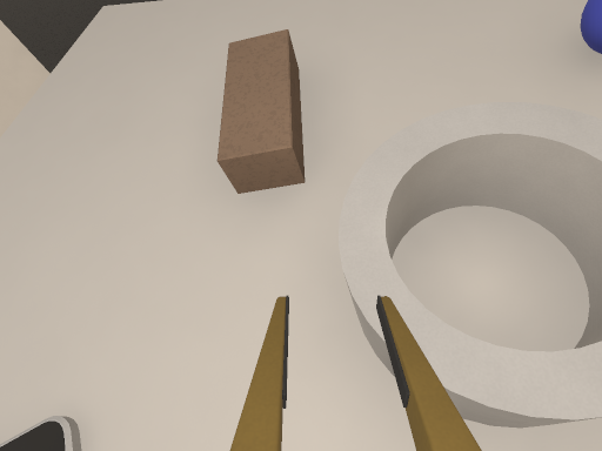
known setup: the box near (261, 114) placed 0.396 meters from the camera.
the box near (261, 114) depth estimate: 0.396 meters.
